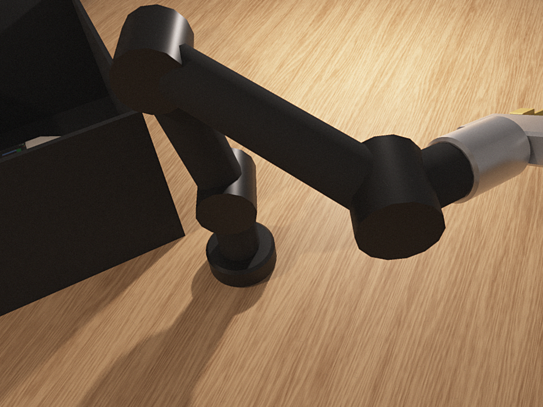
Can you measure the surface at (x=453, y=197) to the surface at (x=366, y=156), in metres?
about 0.083 m
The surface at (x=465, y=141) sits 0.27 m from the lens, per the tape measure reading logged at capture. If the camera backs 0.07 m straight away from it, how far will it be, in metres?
0.34 m
